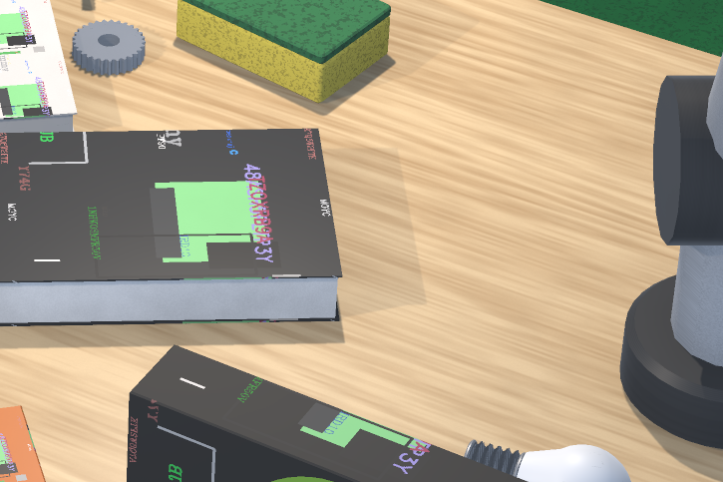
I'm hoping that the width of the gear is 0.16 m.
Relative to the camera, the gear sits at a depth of 2.1 m.
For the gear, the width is 0.04 m.
